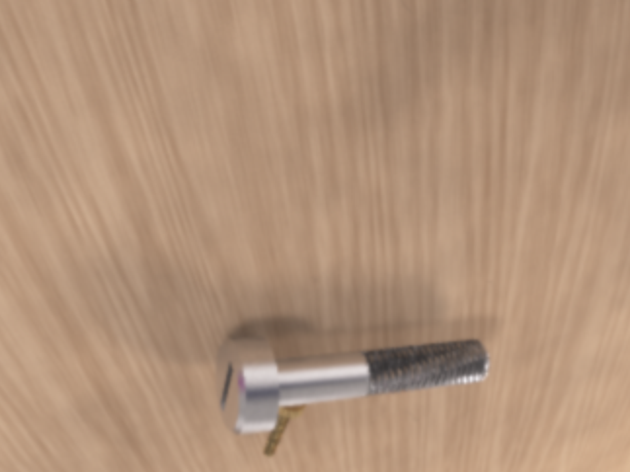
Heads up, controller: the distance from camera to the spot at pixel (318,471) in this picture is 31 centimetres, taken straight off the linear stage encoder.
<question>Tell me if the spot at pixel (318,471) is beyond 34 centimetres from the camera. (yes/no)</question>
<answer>no</answer>
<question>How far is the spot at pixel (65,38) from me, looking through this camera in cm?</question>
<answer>15</answer>
